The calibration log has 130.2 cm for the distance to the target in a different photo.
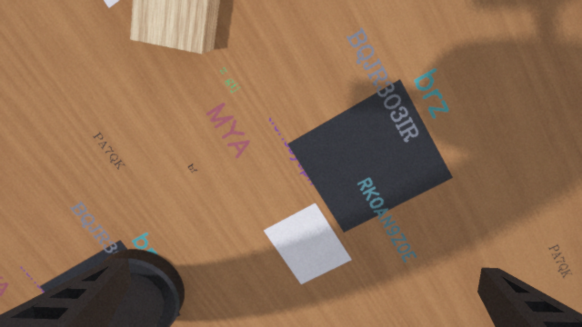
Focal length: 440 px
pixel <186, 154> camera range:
38.8 cm
